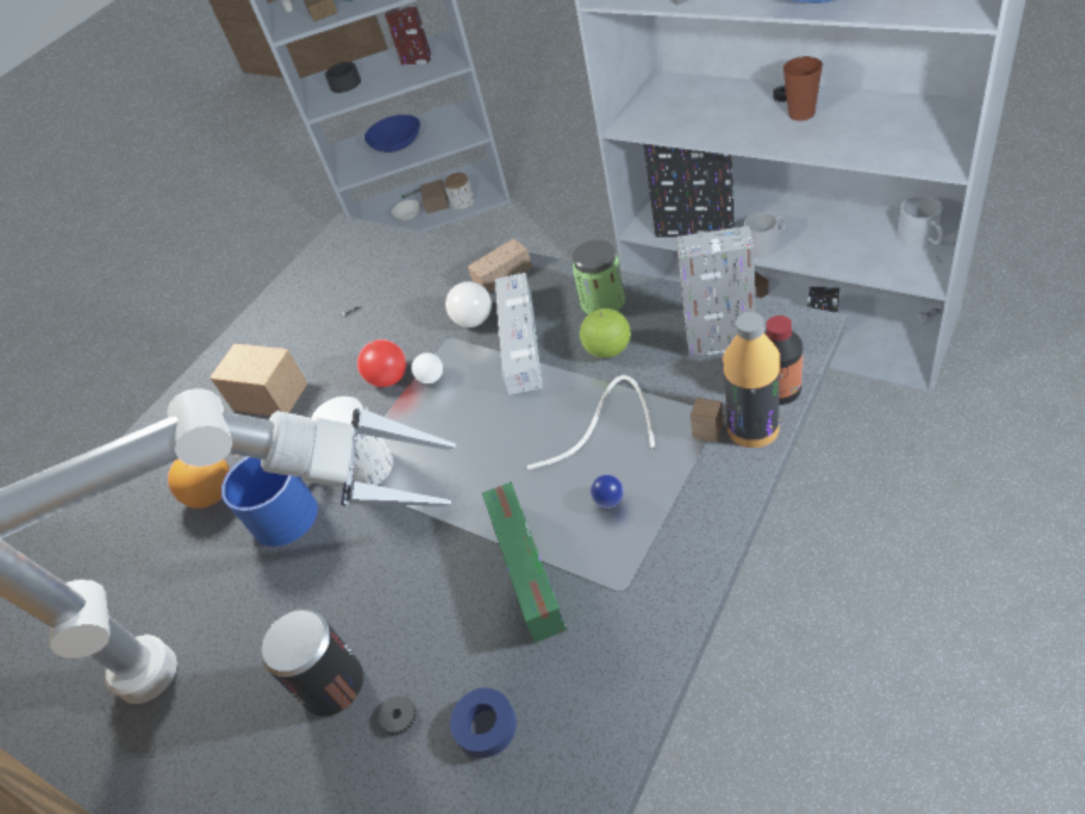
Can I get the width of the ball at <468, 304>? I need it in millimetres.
about 64 mm

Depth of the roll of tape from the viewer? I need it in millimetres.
about 879 mm

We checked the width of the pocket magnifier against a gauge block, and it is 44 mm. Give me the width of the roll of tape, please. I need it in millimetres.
about 67 mm

